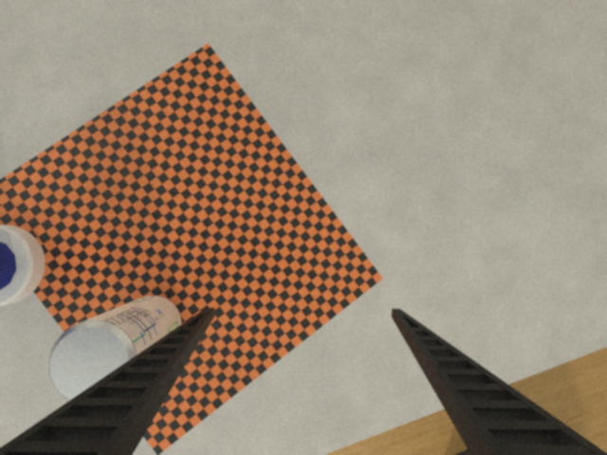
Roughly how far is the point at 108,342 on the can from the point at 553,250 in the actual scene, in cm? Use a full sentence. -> Between the point at 108,342 on the can and the point at 553,250, the distance is 50.8 cm.
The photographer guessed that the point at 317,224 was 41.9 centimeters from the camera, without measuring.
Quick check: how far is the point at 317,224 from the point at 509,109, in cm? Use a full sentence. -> The segment joining the point at 317,224 and the point at 509,109 has a length of 29.8 cm.
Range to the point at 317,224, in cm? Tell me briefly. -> The point at 317,224 is at a depth of 38.1 cm.
